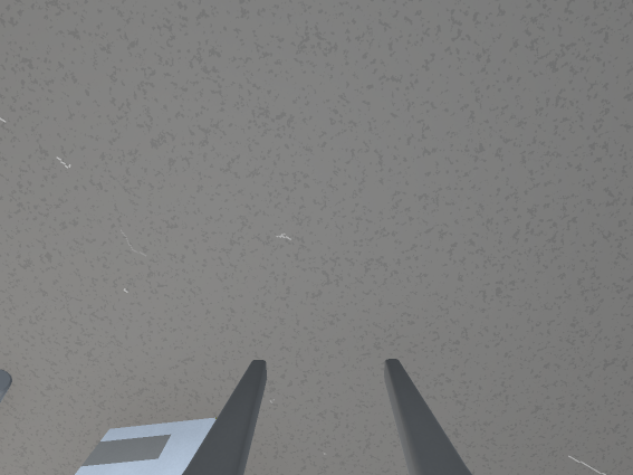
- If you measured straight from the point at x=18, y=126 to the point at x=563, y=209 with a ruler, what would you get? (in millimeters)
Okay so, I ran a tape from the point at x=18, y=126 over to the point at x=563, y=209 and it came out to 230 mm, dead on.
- 230 mm
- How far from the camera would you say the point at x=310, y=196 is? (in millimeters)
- Approximately 144 mm
